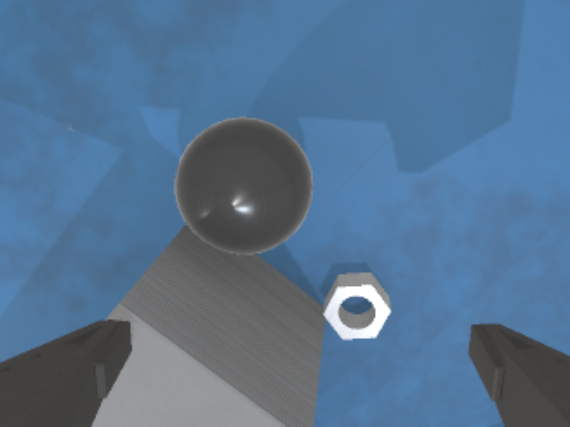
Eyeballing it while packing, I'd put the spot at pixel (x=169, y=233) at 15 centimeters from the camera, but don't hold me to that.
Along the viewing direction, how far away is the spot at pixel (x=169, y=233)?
19.5 centimeters
